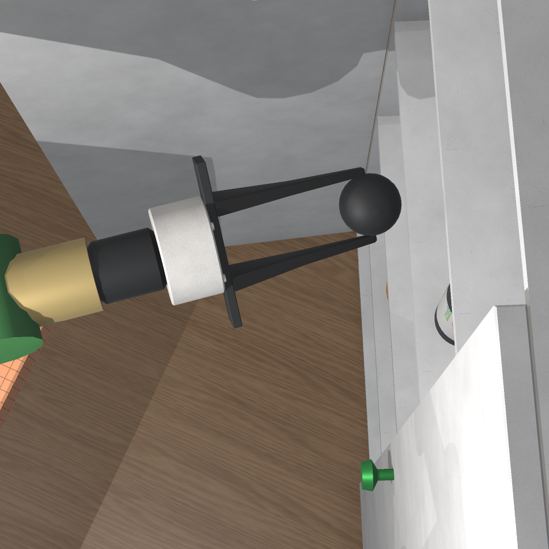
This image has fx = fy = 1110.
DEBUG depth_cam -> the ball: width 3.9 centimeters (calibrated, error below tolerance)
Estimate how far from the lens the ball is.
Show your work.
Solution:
Physical size ≈ 3.9 cm (your figure)
Edges: (339, 204), (401, 204)
Size in the image = 401 - 339 = 62 px
Distance = focal length * physical size / size in the image = 1110 * 3.9 / 62 = 69.8 cm
